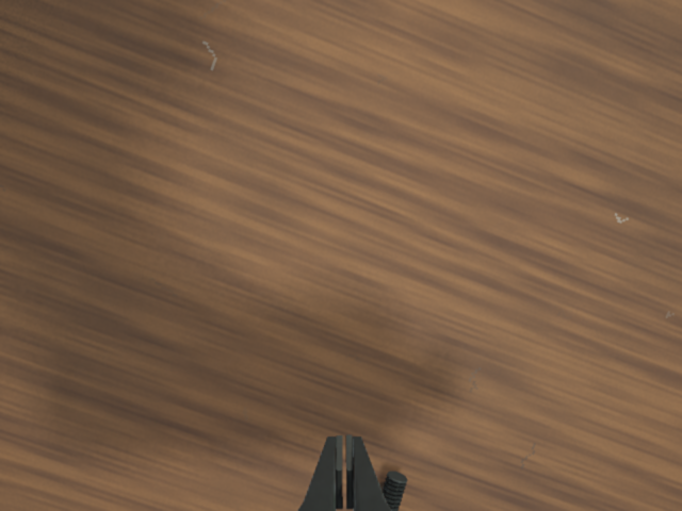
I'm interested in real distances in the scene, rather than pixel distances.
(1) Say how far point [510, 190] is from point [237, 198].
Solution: 7.3 cm
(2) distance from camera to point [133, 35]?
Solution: 14.5 cm
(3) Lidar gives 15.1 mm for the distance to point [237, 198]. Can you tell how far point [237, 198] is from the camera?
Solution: It looks closer to 15.1 cm, so I'd double-check that 15.1 mm.
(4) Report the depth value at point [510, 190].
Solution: 15.4 cm
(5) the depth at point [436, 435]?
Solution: 16 cm
